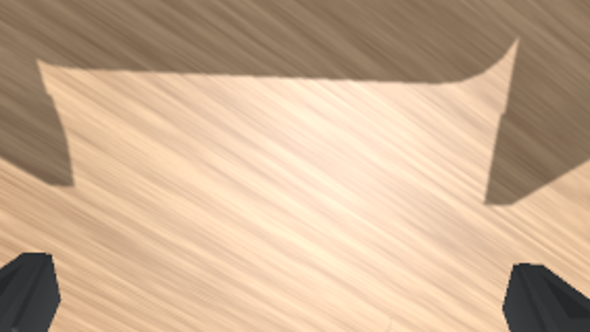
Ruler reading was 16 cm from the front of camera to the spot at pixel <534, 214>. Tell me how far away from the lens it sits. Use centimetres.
It's 16 cm away.

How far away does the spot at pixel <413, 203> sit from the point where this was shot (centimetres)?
15.9 cm.

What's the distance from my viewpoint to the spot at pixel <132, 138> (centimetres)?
15.1 cm from the camera.

